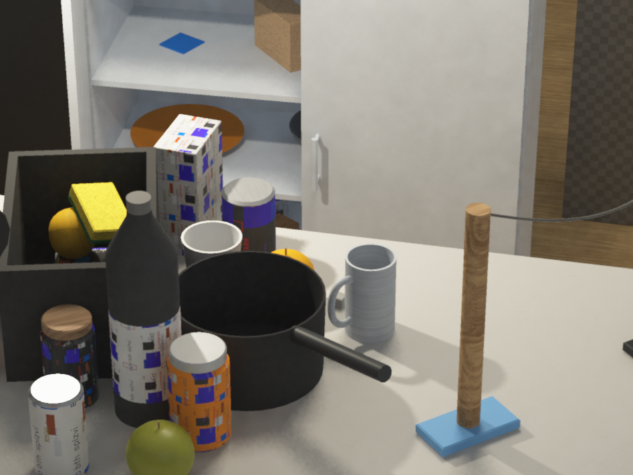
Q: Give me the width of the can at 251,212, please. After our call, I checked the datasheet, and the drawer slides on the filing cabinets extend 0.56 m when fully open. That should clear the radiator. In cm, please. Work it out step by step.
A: Distance from the camera: about 301.3 cm
Edge pixels: (222, 215), (275, 215)
Size in the image = 275 - 222 = 53 px
Focal length: about 2200 px
True size = distance from the camera * size in the image / focal length = 301.3 * 53 / 2200 = 7.3 cm
